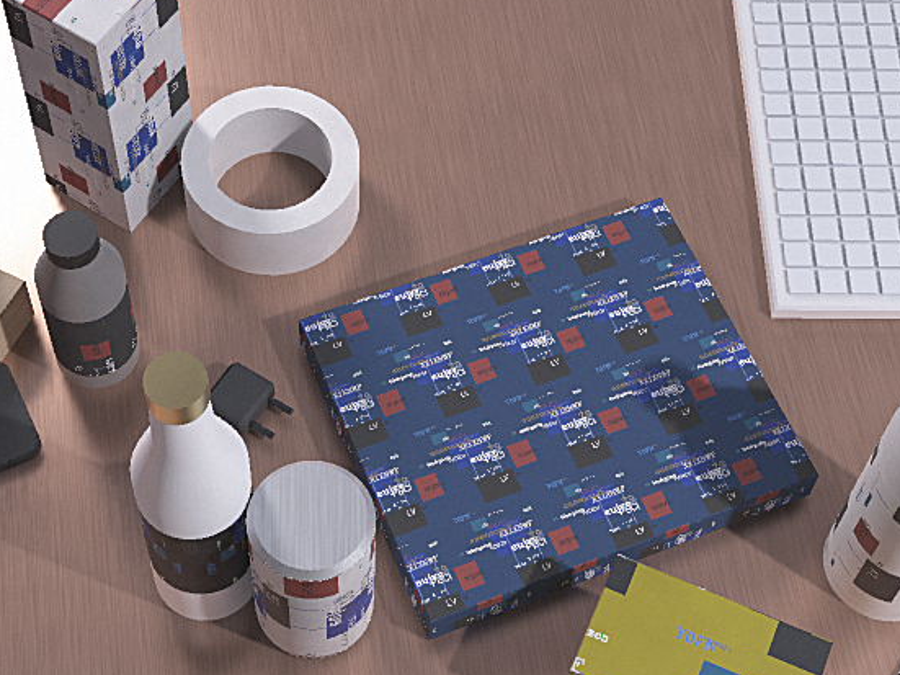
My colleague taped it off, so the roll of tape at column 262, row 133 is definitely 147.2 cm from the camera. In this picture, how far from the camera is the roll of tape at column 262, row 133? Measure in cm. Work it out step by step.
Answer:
Distance from the camera = 147.2 cm (given)
There's nothing to calculate: the depth is 147.2 cm.
